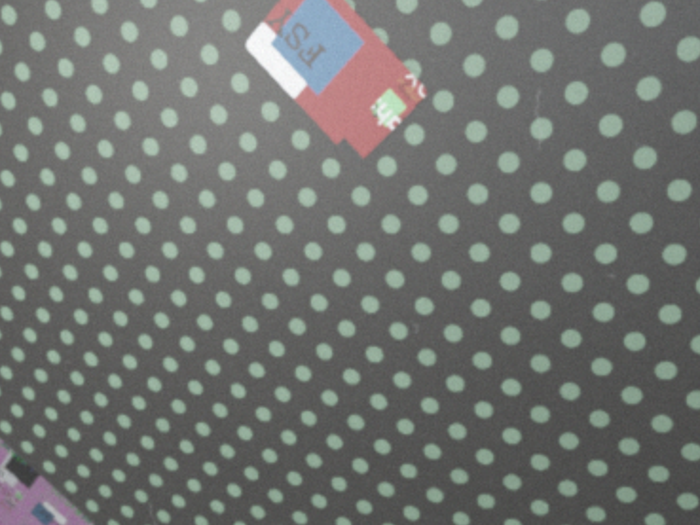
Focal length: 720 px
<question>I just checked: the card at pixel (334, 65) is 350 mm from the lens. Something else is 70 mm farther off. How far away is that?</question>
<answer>420 mm</answer>
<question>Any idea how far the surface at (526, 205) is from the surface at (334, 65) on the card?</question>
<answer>approx. 114 mm</answer>
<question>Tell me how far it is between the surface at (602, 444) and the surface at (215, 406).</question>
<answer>approx. 227 mm</answer>
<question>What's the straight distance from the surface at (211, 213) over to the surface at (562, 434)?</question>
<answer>approx. 224 mm</answer>
